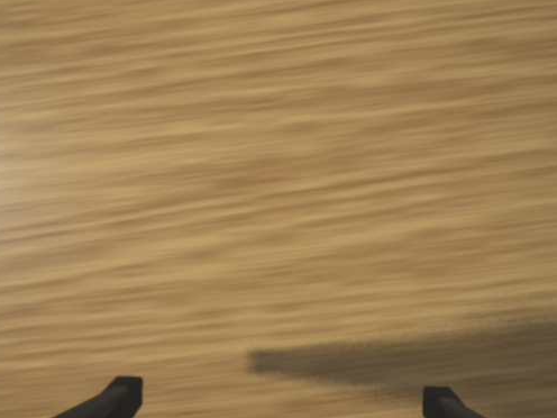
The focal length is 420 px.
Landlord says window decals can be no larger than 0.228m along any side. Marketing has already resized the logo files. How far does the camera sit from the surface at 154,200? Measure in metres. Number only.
0.17
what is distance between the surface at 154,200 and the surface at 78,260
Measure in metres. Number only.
0.04
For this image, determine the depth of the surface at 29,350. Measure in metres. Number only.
0.174
